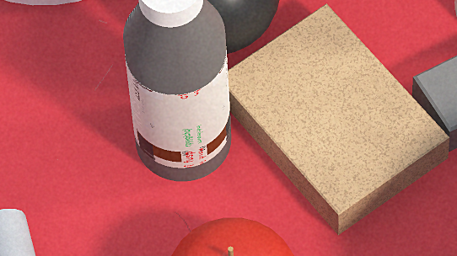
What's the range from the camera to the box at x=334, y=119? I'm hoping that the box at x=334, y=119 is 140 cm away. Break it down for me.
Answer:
True size ≈ 10.0 cm
Edges: (268, 43), (399, 192)
Size in the image = √((399 − 268)² + (192 − 43)²) = 198 px
Focal length ≈ 2910 px
Depth = focal length × true size ÷ size in the image = 2910 × 10.0 ÷ 198 = 147.0 cm
